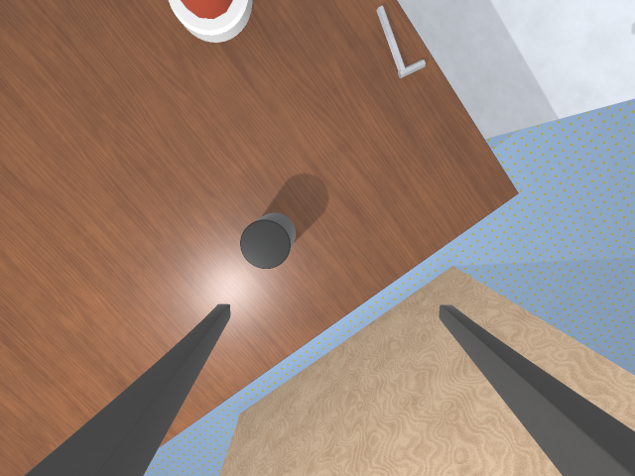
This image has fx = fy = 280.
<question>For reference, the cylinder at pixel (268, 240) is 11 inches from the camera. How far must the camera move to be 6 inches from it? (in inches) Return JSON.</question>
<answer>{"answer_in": 5}</answer>
